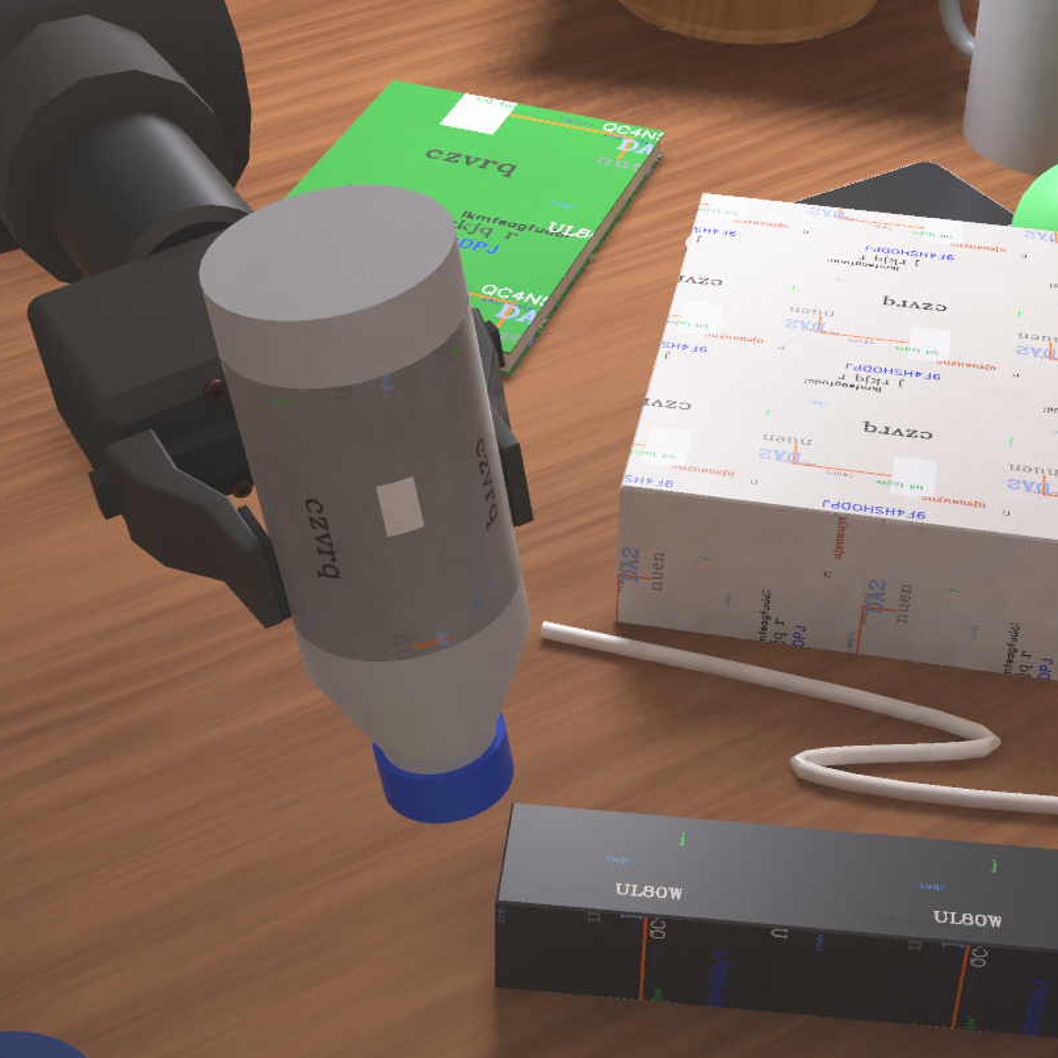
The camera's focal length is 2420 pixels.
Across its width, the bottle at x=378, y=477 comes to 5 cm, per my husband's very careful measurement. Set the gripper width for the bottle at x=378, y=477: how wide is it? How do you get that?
Physical size: about 5.0 cm, as given
So the width is 5.0 cm.
